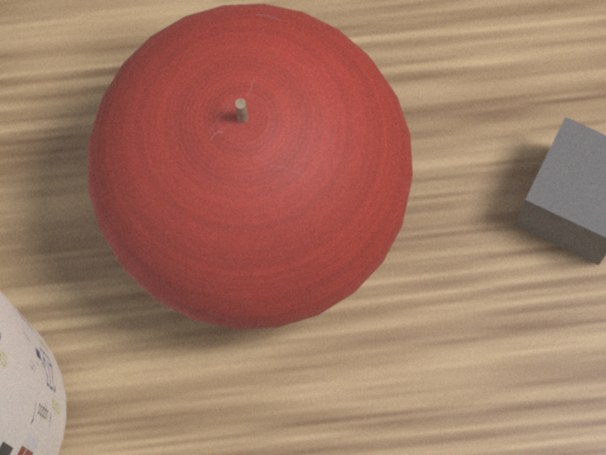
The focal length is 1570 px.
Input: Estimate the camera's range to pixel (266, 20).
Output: about 38.7 centimetres
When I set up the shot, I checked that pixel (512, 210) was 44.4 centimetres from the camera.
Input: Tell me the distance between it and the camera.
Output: 44.4 centimetres
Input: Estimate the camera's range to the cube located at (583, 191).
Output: about 41.8 centimetres
